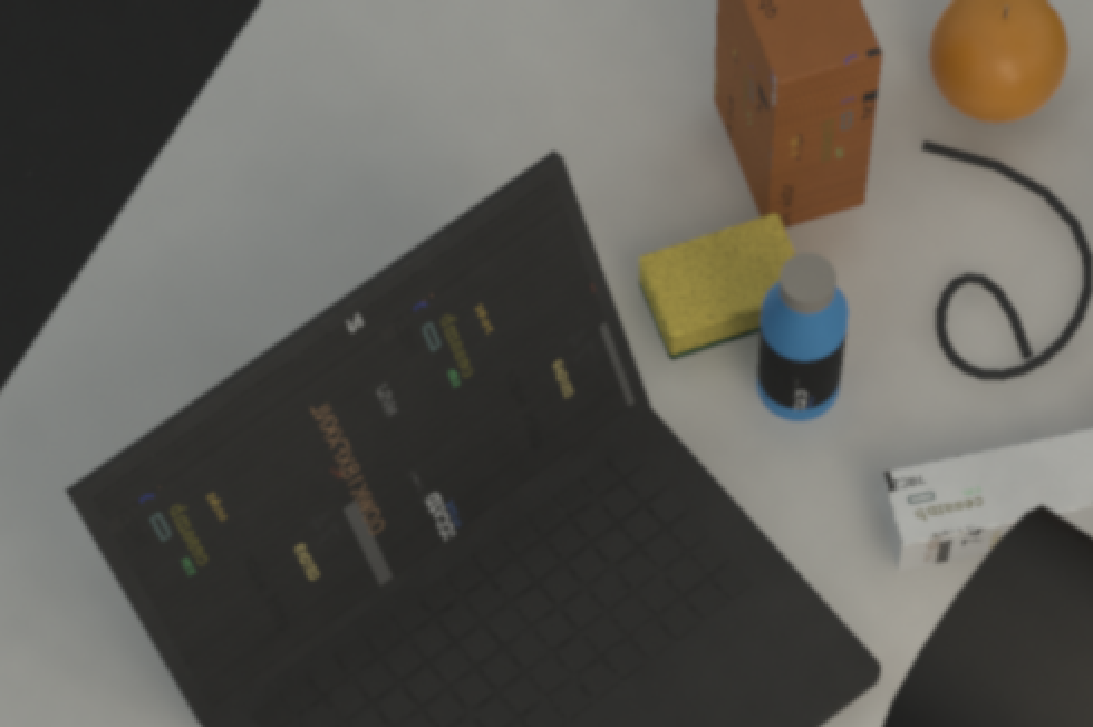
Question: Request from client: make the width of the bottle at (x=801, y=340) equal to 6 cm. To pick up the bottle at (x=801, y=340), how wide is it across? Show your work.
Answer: Distance ≈ 172.8 cm
Endpoints: (762, 333), (844, 339)
Size in pixels = √((844 - 762)² + (339 - 333)²) = 82 px
Focal length ≈ 3180 px
Physical size = distance × size in pixels / focal length = 172.8 × 82 / 3180 = 4.5 cm
